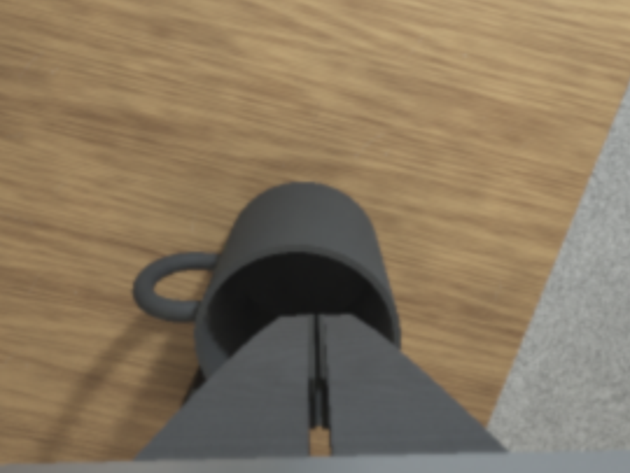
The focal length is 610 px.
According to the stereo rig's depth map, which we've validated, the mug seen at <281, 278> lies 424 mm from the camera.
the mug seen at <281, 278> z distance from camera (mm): 424
